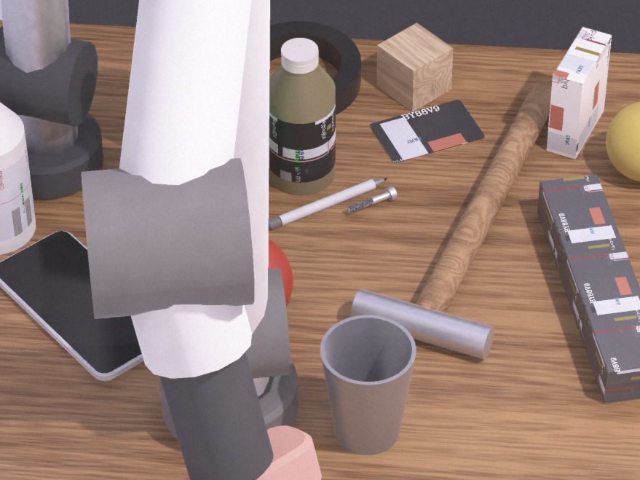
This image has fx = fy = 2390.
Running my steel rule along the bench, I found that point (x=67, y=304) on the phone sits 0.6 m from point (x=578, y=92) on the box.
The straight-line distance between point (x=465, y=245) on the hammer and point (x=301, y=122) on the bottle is 0.2 m.
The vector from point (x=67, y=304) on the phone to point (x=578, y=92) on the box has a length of 0.6 m.
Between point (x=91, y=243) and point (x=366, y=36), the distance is 1.7 m.
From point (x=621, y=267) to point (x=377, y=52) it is 0.4 m.
